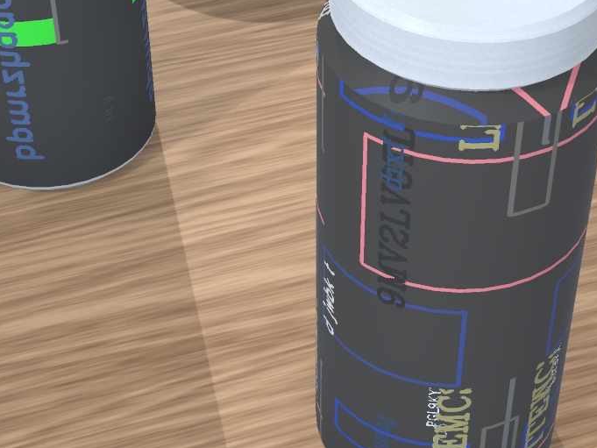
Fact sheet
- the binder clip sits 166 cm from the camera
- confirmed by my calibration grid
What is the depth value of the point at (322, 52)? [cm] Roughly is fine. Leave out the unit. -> 31
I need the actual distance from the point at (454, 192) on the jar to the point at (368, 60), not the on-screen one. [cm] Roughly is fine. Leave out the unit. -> 3
